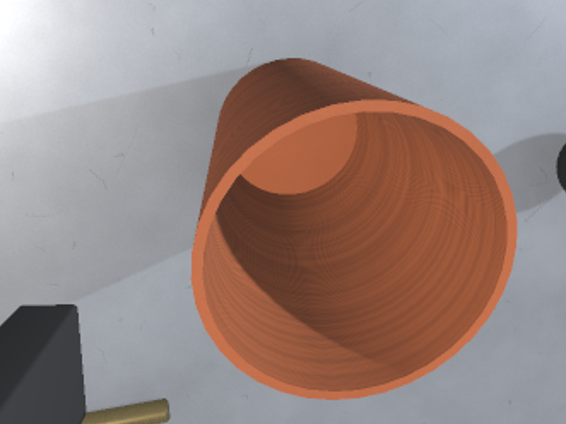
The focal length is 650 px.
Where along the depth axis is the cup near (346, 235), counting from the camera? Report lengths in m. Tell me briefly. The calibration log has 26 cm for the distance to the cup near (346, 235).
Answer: That's 0.26 m.
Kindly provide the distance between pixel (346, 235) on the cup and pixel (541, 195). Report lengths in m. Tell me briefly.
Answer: 0.12 m
